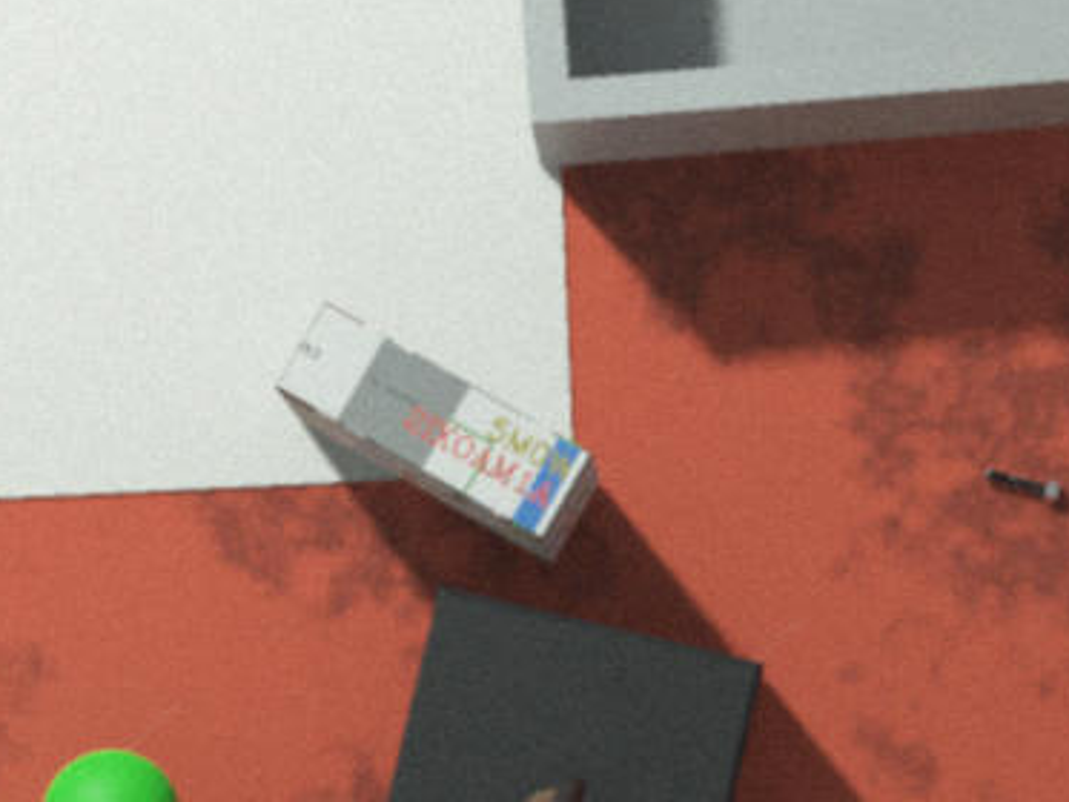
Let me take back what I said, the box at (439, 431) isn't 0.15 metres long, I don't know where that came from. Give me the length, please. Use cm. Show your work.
Depth ≈ 142.1 cm
Edges: (295, 350), (581, 513)
Size in pixels = √((581 - 295)² + (513 - 350)²) = 329 px
Focal length ≈ 5040 px
True size = depth · size in pixels / focal length = 142.1 · 329 / 5040 = 9.3 cm
